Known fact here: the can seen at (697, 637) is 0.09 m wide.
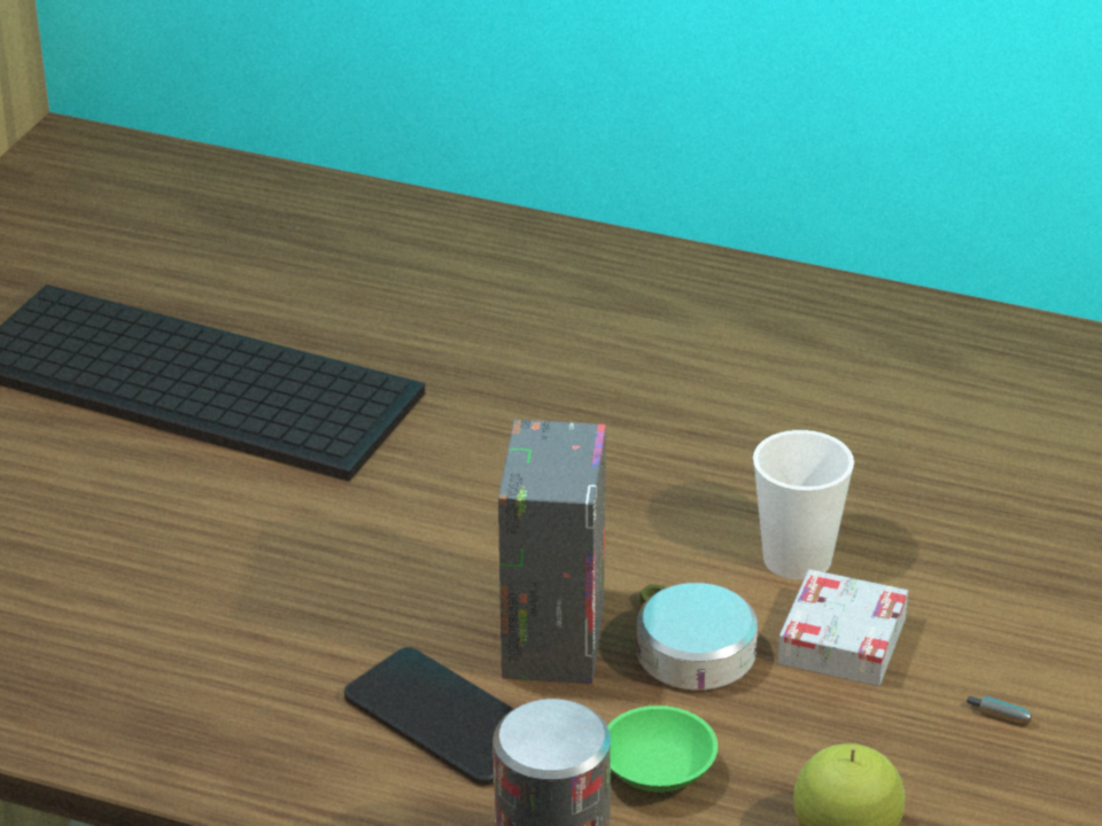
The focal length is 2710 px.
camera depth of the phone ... 2.03 m
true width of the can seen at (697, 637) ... 0.09 m
